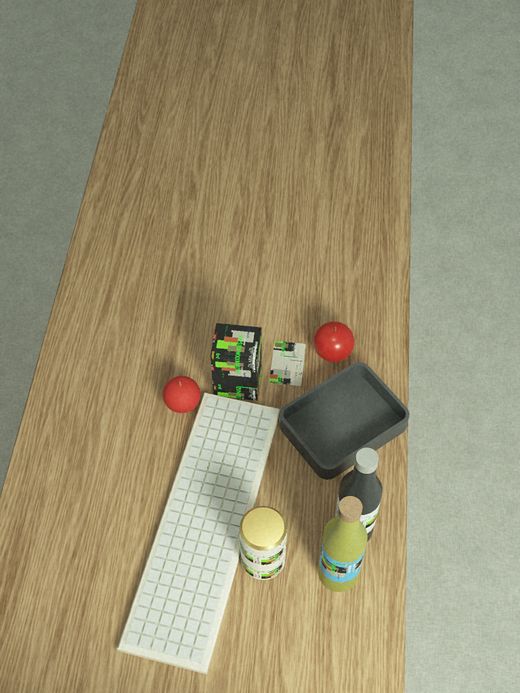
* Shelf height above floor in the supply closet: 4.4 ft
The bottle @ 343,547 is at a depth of 4.1 ft.
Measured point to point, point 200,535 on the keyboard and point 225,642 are 0.5 ft apart.
